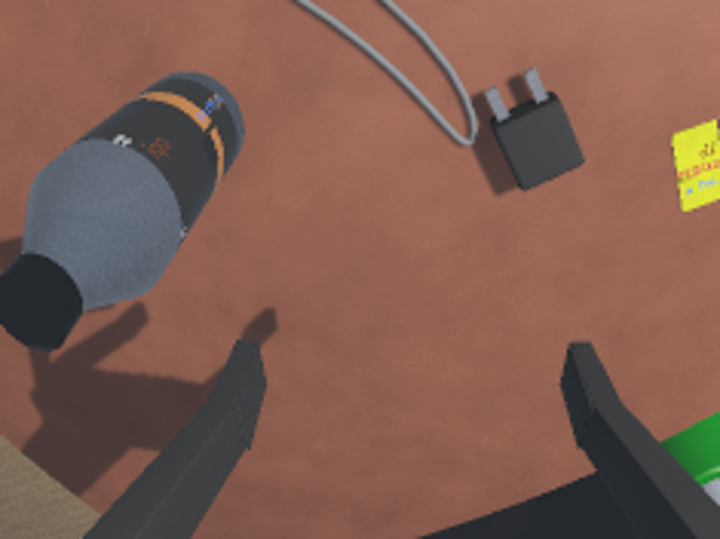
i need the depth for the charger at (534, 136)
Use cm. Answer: 27 cm
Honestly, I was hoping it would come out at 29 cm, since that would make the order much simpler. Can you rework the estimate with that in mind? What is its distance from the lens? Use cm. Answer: 27 cm
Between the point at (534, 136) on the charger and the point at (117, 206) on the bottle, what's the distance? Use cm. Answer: 20 cm
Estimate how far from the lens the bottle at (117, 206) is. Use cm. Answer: 19 cm
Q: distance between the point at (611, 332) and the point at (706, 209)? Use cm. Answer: 11 cm
